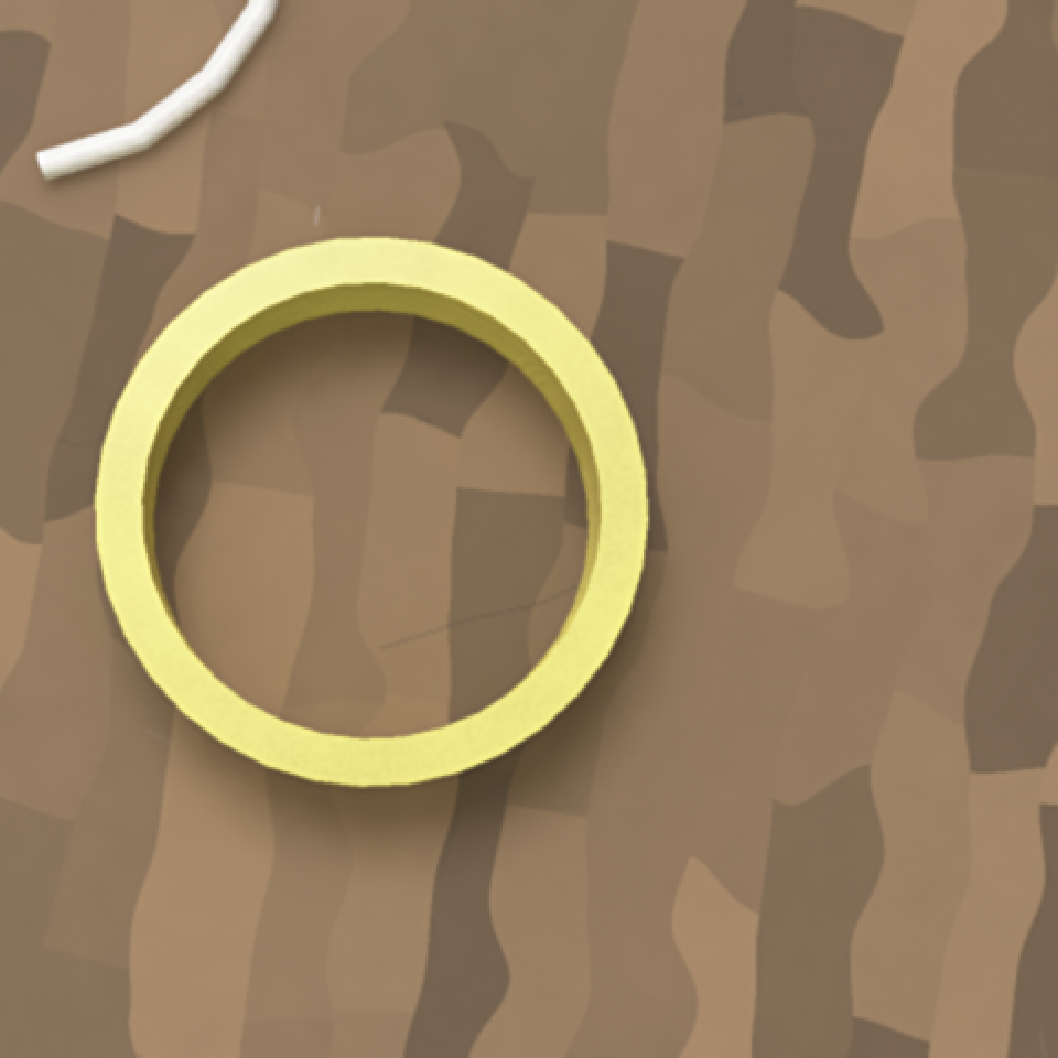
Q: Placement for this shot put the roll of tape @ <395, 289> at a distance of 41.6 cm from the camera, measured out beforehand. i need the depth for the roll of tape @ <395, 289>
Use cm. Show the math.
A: Depth = 41.6 cm, as given
Answer: 41.6 cm
